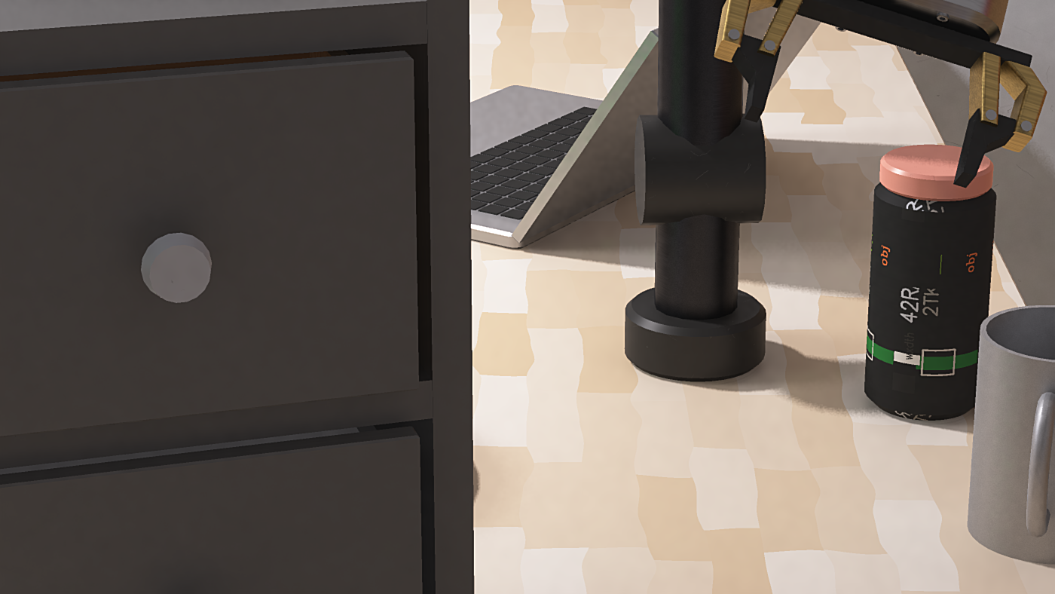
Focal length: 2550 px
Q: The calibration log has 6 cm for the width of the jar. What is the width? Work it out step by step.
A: Actual size ~ 6.0 cm, as given
So the width is 6.0 cm.
